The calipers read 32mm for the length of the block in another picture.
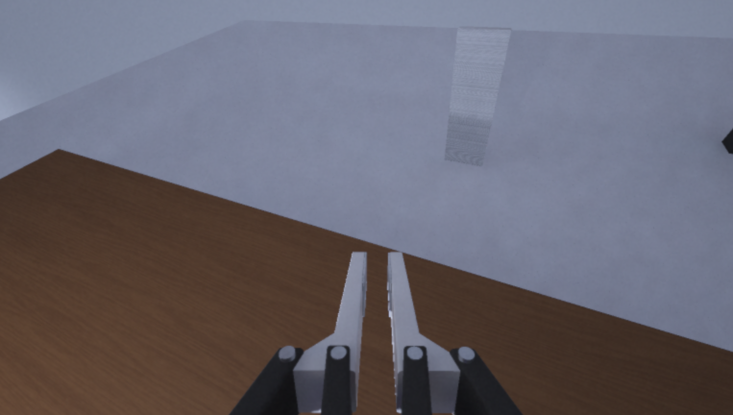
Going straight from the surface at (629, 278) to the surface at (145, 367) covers 1658mm.
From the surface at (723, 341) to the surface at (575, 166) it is 1030mm.
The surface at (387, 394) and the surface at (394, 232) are 1216mm apart.
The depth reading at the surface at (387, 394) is 358mm.
